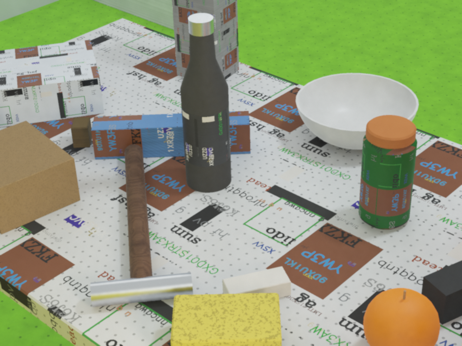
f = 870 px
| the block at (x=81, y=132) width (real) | 2.8 cm |
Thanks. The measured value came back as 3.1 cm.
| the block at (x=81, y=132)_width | 3.1 cm |
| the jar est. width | 6.9 cm |
